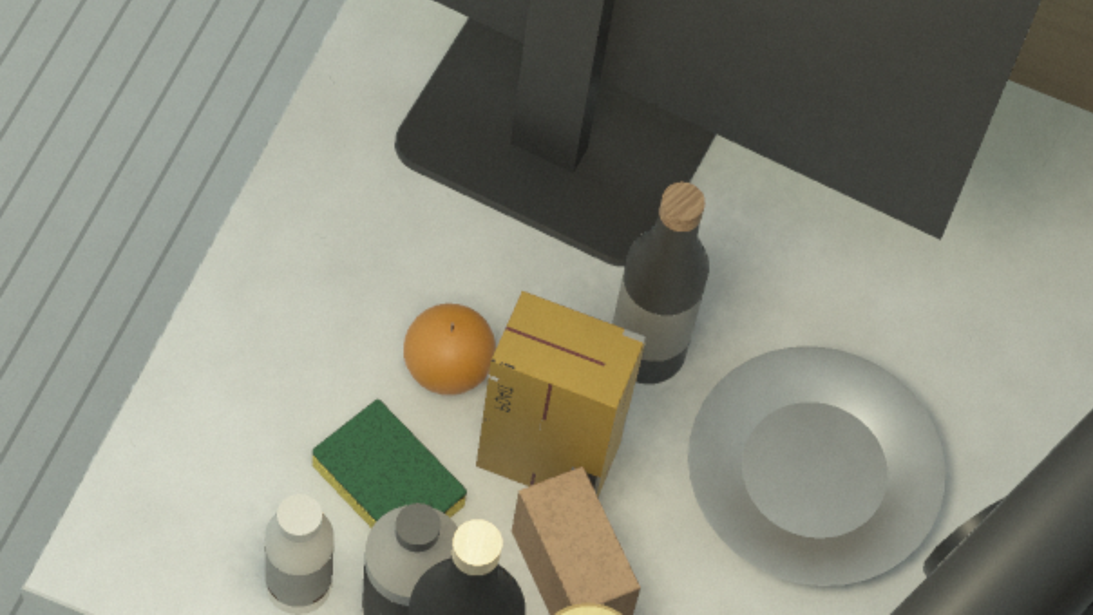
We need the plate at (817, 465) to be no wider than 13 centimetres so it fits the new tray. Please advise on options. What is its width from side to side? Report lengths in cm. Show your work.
Distance ~ 213.1 cm
Edges: (726, 375), (908, 556)
Size in the image = sqrt((908 - 726)**2 + (556 - 375)**2) = 257 px
Focal length ~ 2860 px
Actual size = distance * size in the image / focal length = 213.1 * 257 / 2860 = 19.1 cm
